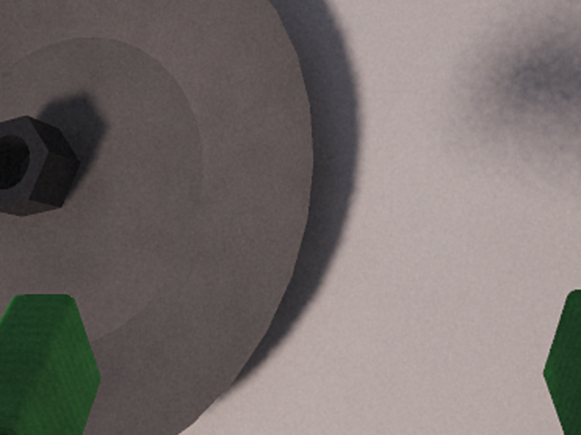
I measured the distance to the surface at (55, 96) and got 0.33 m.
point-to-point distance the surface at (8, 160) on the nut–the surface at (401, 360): 0.215 m
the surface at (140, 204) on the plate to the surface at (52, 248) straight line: 0.052 m
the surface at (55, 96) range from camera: 0.33 m
